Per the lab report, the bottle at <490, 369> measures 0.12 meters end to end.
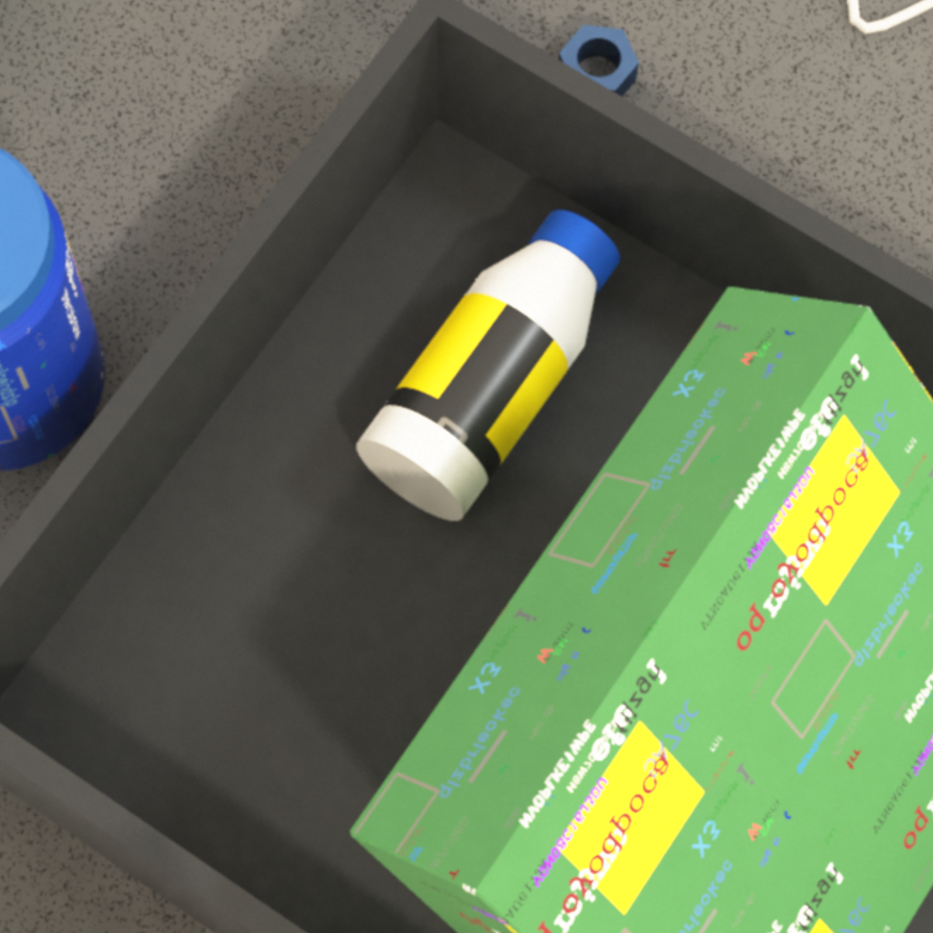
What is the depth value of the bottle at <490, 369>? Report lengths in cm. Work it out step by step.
Physical span ≈ 12.0 cm (from the question)
Edges: (399, 494), (593, 225)
Span in the image = √((593 - 399)² + (494 - 225)²) = 332 px
Focal length ≈ 2400 px
Depth = focal length · physical span / span in the image = 2400 · 12.0 / 332 = 86.7 cm
